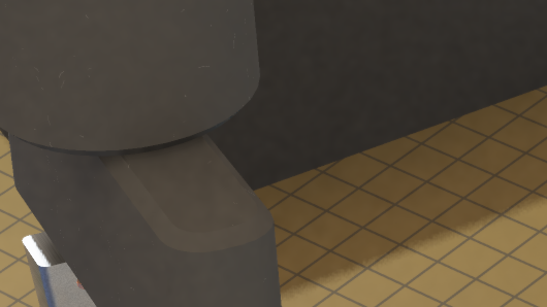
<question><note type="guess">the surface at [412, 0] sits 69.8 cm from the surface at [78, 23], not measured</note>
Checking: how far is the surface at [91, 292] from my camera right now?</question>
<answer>About 94.3 cm.</answer>
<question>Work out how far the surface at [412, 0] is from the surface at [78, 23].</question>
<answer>About 64.5 cm.</answer>
